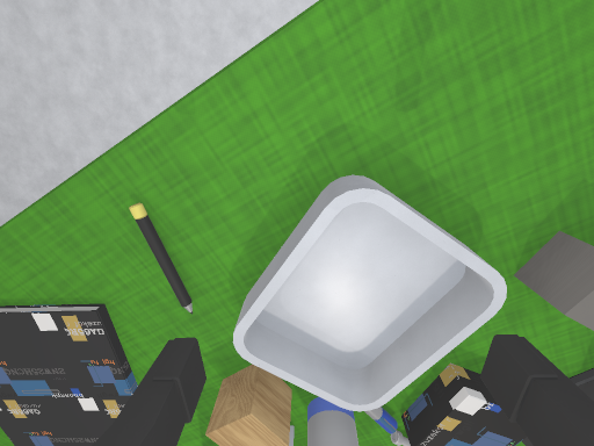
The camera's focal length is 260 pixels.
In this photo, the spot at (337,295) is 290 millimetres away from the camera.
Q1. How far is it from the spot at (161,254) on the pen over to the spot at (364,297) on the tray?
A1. Straight line: 221 millimetres.

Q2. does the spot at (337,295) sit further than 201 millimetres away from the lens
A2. Yes

